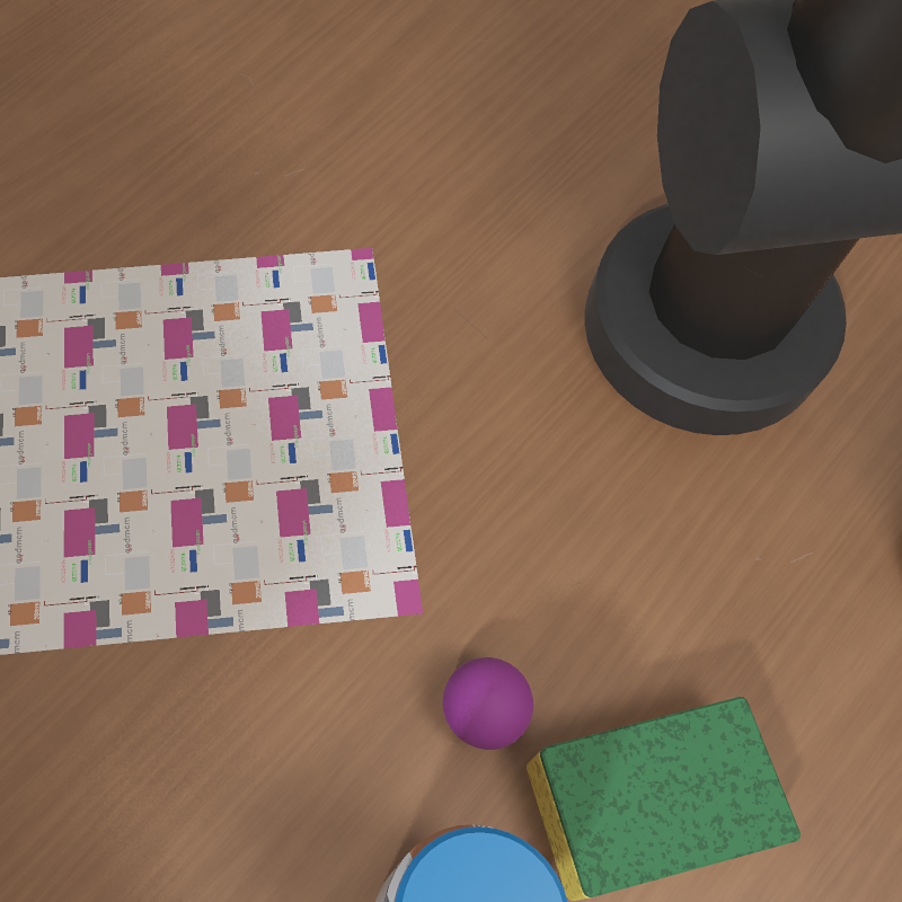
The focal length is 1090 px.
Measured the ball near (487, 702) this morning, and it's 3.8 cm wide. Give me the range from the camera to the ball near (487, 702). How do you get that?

Actual span = 3.8 cm (as stated)
Opposite edges: (443, 703), (532, 703)
Apparent span = 532 - 443 = 89 px
Distance = focal length · actual span / apparent span = 1090 · 3.8 / 89 = 46.5 cm
